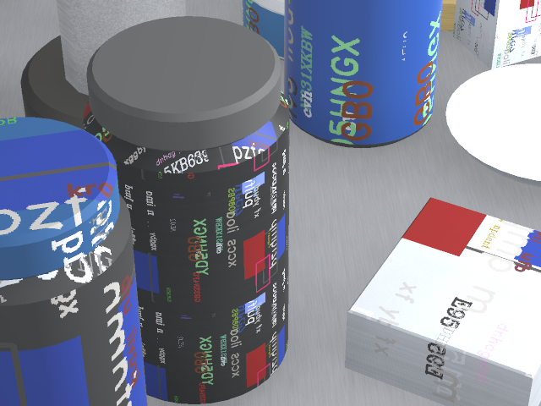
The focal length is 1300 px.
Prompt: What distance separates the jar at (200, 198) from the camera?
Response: approximately 42.4 centimeters

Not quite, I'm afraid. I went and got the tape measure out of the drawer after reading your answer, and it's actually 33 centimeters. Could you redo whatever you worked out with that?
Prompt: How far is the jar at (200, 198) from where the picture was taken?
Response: 33 centimeters

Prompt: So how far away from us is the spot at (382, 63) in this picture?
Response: approximately 45.8 centimeters

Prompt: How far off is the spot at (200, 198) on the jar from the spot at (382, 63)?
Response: approximately 14.8 centimeters

